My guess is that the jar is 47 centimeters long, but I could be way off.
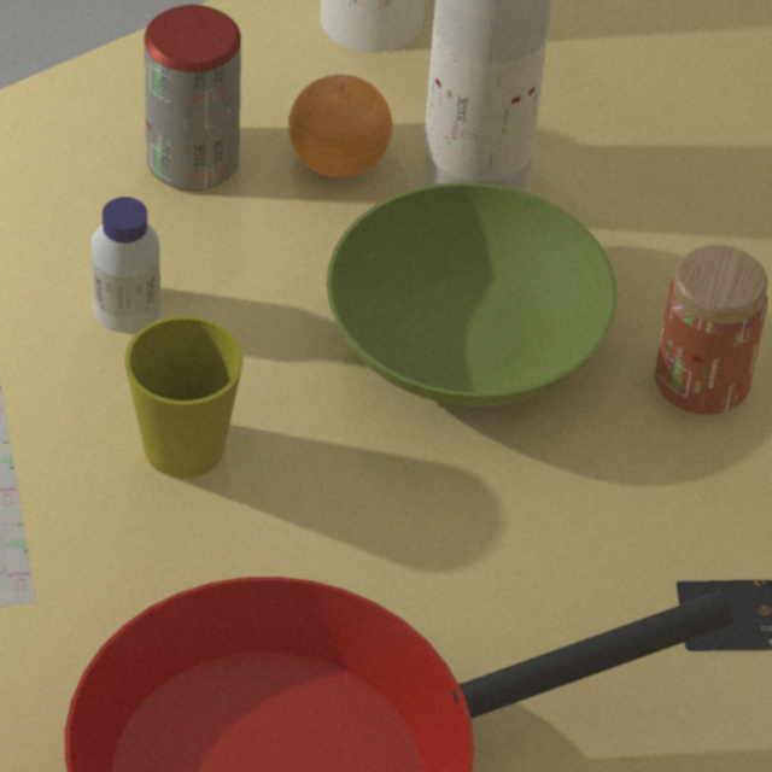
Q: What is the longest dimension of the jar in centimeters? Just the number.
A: 11
